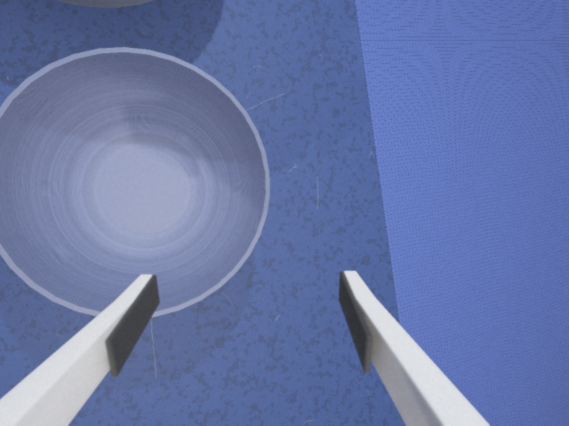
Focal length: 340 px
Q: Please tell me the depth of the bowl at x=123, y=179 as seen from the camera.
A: 25.2 centimeters
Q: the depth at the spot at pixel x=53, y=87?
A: 19.9 centimeters
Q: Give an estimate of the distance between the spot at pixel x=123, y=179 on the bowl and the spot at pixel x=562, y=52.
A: 166.7 centimeters
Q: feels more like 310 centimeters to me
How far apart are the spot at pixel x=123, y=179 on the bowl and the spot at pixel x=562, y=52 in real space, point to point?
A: 166.7 centimeters
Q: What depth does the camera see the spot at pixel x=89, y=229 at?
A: 23.9 centimeters
